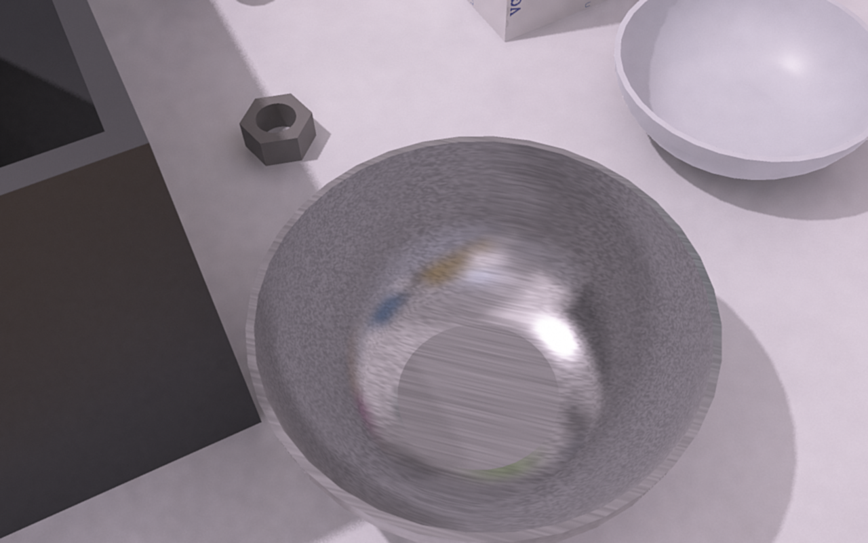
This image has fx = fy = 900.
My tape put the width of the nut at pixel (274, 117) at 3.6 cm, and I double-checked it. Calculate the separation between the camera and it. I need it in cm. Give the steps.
Actual size: about 3.6 cm (from the question)
Edges: (242, 135), (313, 123)
Apparent size = sqrt((313 - 242)^2 + (135 - 123)^2) = 72 px
Depth = focal length * actual size / apparent size = 900 * 3.6 / 72 = 45.0 cm
